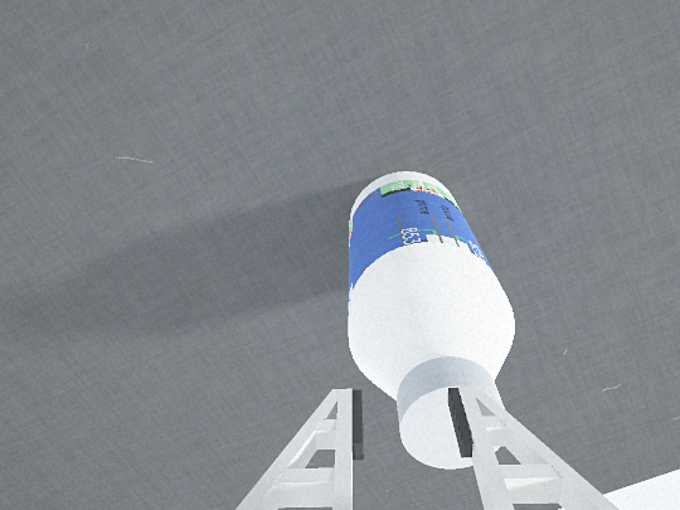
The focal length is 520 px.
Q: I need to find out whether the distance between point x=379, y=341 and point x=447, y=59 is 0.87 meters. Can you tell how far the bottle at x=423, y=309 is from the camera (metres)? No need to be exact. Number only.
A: 0.17
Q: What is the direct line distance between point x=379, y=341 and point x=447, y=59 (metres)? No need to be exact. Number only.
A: 0.15
